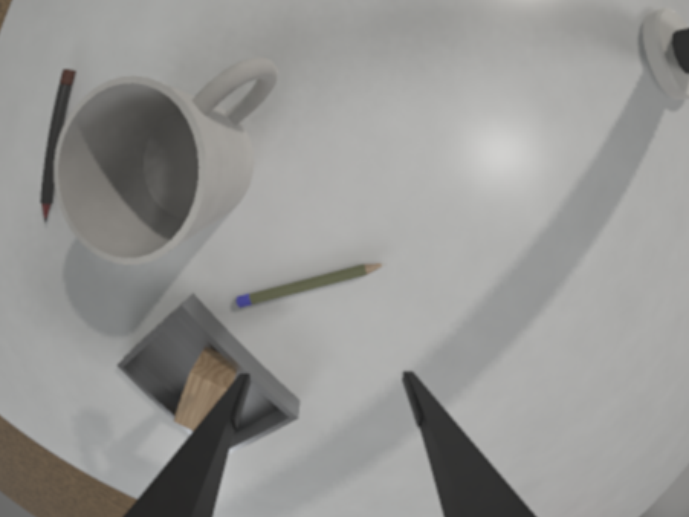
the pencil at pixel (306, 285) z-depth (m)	0.22
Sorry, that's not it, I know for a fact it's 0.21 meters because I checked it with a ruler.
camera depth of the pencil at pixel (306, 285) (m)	0.21
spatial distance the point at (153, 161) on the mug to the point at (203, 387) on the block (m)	0.15
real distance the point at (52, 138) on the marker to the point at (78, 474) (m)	2.65
